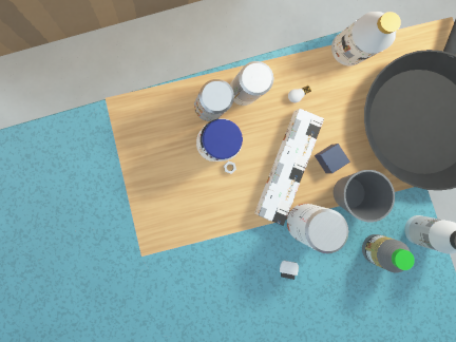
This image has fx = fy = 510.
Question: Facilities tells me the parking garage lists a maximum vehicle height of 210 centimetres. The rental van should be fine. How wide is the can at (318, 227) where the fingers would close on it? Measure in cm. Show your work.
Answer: Depth ~ 75.3 cm
Opposite edges: (308, 245), (327, 208)
Size in pixels = sqrt((327 - 308)**2 + (245 - 208)**2) = 42 px
Actual size = depth * size in pixels / focal length = 75.3 * 42 / 510 = 6.2 cm
